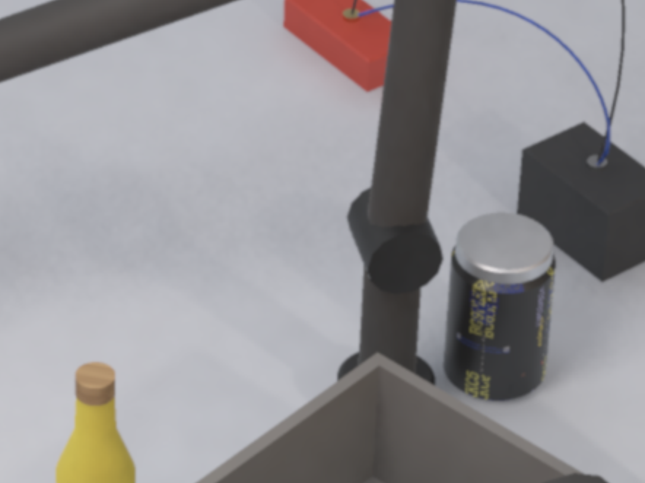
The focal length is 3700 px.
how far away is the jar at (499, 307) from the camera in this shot Roughly 9.8 ft.
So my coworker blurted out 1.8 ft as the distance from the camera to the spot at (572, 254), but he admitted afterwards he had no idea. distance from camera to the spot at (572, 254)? Roughly 10.5 ft.
